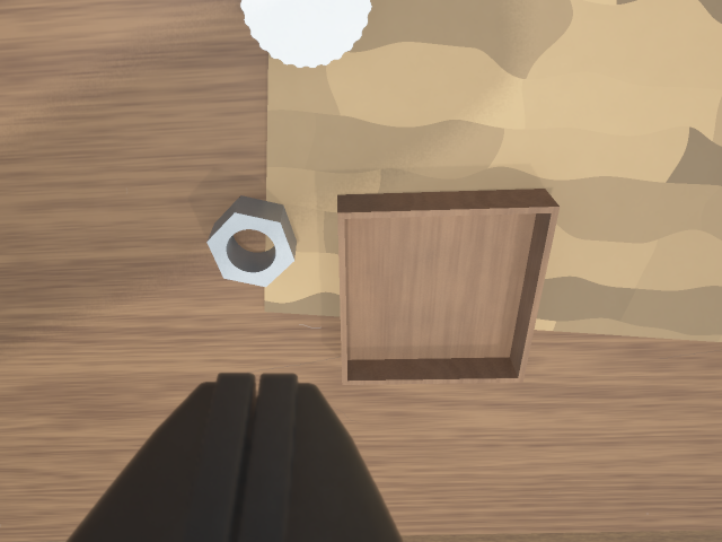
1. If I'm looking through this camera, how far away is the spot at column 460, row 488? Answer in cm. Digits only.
40.7
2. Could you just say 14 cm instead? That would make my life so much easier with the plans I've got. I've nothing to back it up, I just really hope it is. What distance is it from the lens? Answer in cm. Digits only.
40.7
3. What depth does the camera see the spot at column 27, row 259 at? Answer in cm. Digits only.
29
